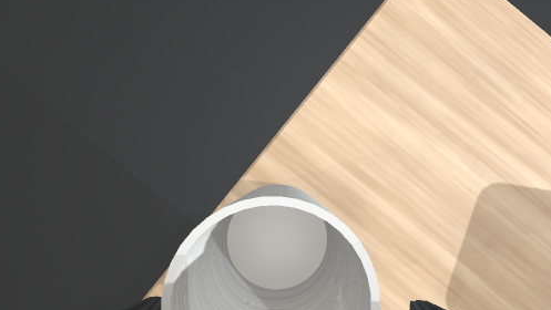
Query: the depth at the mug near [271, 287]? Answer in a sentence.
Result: The camera sees the mug near [271, 287] at a depth of 7.1 in.
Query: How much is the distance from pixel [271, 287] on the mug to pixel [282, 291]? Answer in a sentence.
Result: Taking depth into account, pixel [271, 287] on the mug and pixel [282, 291] are 0.3 in apart.
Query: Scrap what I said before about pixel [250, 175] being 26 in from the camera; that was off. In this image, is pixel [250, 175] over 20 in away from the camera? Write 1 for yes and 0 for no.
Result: 0
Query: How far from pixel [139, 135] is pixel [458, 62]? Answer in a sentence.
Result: Pixel [458, 62] and pixel [139, 135] are 45.2 in apart.
